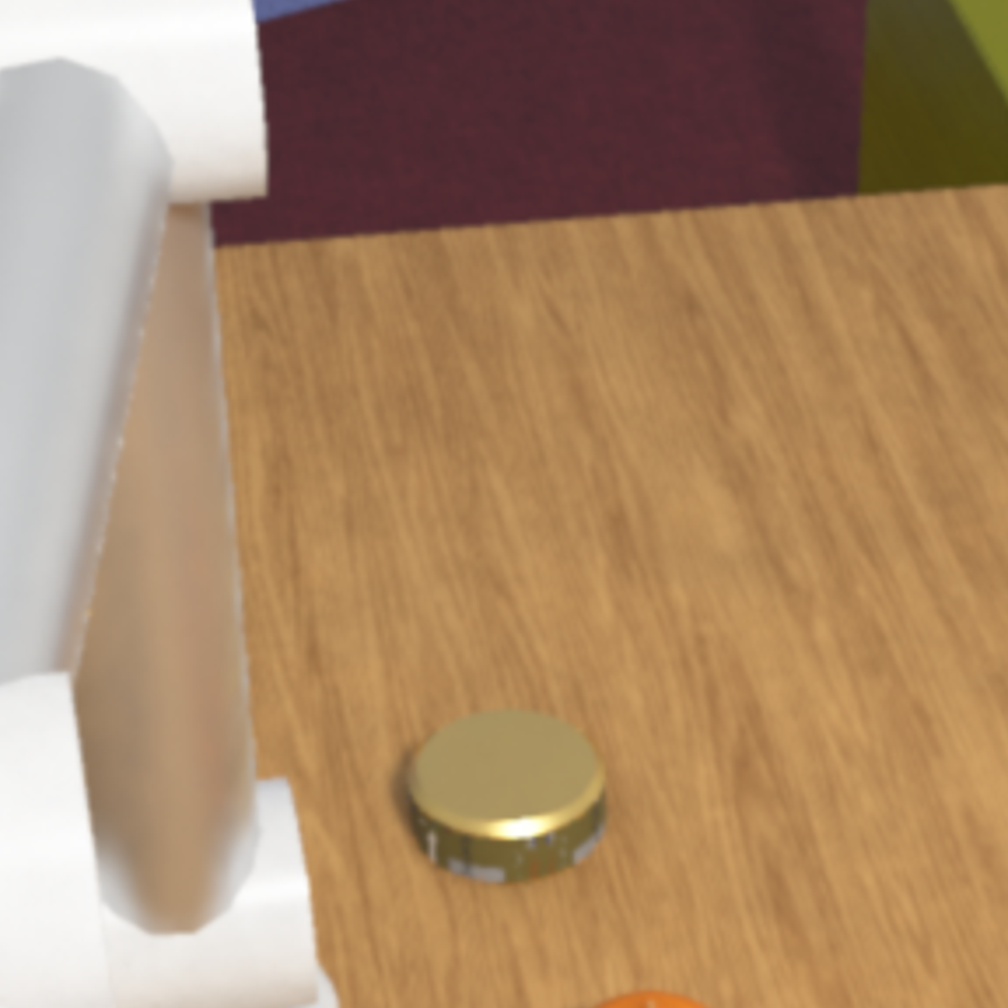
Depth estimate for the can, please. 1.35 m
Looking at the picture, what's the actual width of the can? 0.08 m
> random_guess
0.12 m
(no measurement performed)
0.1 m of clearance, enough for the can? yes
